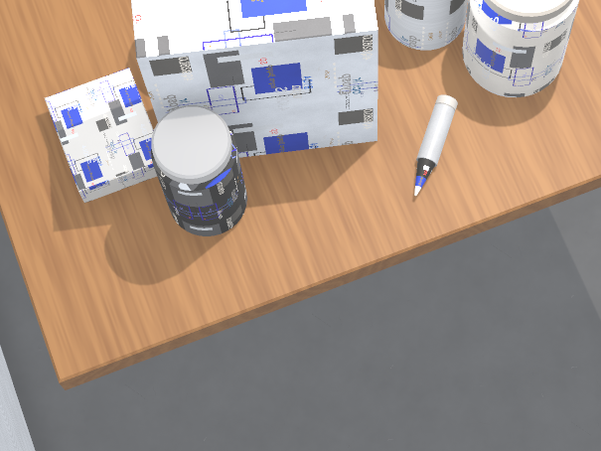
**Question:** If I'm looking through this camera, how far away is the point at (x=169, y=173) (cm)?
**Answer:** 114.9

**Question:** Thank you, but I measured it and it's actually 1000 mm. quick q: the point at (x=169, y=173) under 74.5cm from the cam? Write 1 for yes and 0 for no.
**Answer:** 0

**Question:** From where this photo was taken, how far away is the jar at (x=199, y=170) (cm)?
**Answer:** 99.8

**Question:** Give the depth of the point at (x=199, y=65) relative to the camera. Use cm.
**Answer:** 97.2

